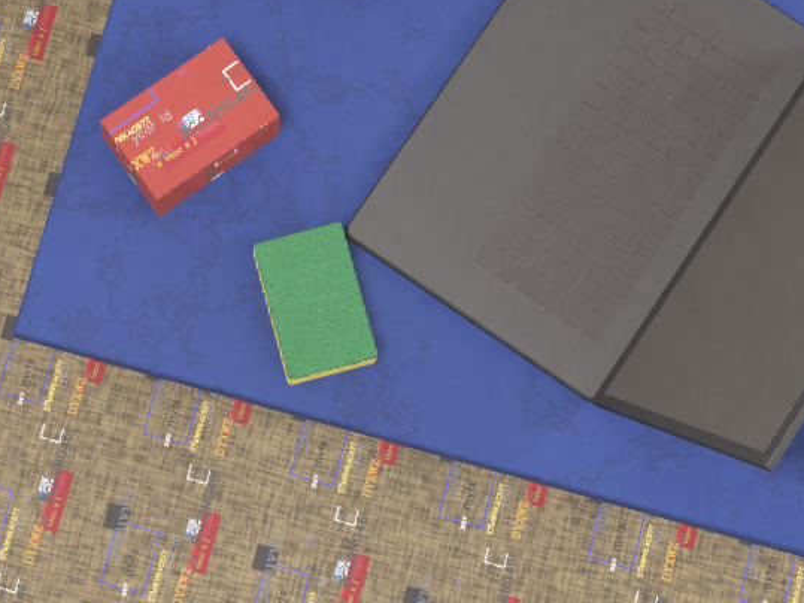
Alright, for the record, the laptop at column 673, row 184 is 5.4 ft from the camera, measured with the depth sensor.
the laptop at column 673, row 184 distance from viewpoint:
5.4 ft.
